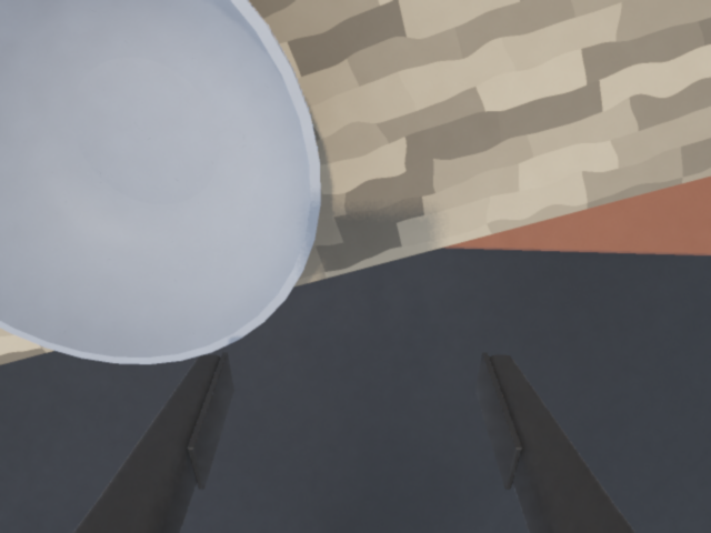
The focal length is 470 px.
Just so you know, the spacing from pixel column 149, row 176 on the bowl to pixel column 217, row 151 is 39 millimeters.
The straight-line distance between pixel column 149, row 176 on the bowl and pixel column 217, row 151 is 39 millimeters.
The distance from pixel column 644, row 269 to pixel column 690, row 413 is 710 millimeters.
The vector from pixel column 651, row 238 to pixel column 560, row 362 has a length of 1541 millimeters.
